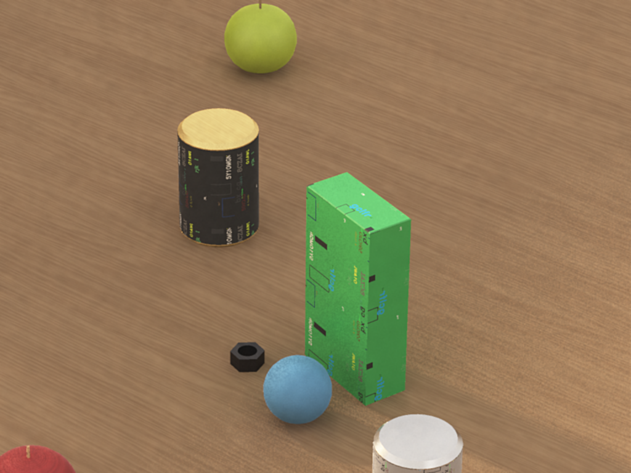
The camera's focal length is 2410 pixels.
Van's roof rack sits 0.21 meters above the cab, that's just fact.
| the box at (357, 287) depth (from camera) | 1.97 meters |
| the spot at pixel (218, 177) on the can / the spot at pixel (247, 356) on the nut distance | 0.21 meters |
